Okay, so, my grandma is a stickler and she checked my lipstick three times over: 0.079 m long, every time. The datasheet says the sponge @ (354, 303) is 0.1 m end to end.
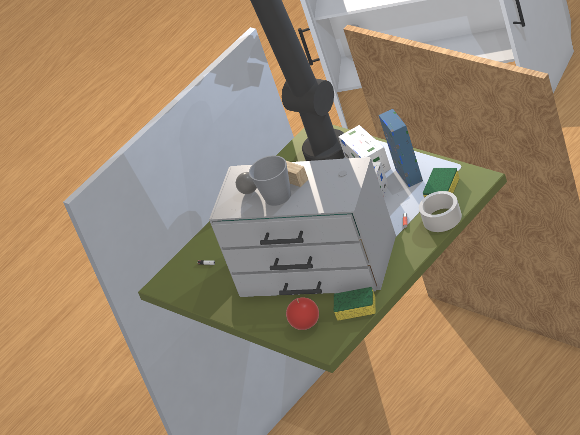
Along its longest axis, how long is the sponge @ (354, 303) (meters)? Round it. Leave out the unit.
0.1

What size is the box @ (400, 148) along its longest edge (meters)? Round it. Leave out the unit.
0.2

